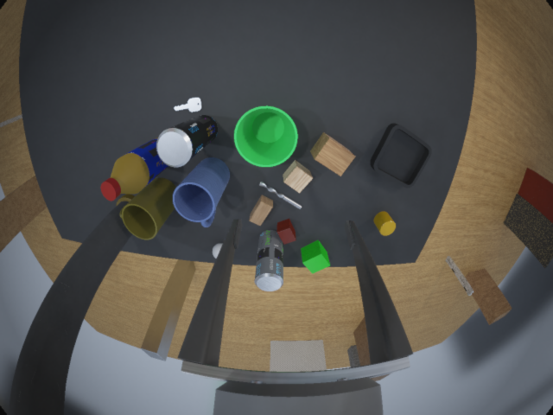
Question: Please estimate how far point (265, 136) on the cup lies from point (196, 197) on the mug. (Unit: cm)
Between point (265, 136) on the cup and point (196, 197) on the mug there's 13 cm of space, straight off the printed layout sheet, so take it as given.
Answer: 13

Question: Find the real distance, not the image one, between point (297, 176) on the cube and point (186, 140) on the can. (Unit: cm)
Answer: 15.4

